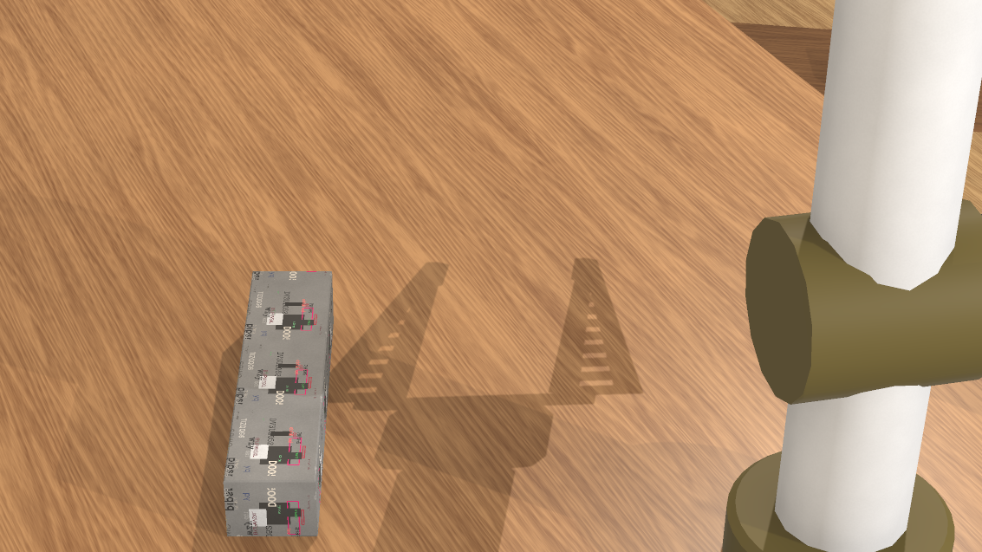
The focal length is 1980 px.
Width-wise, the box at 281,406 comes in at 1.9 in.
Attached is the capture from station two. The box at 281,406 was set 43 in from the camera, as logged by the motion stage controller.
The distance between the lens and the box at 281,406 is 43 in.
